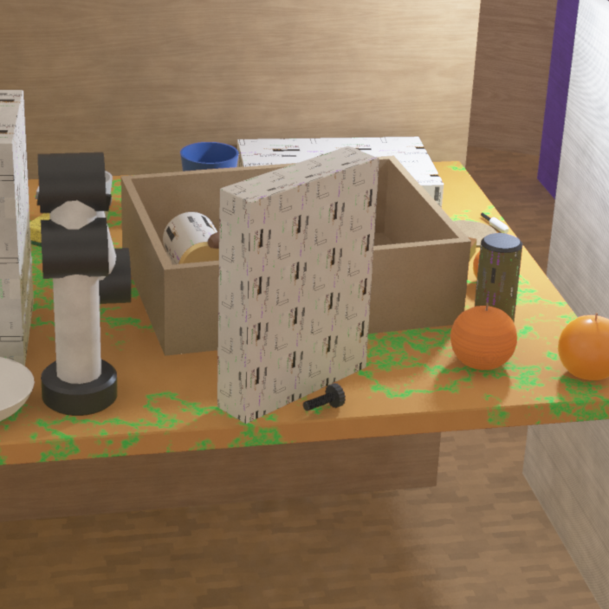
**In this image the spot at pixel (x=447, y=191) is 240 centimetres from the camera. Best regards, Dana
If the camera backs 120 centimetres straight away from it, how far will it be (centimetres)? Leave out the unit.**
360

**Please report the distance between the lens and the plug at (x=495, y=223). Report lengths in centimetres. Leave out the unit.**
227

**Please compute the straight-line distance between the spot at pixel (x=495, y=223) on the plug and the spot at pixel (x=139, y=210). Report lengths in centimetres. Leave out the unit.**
57

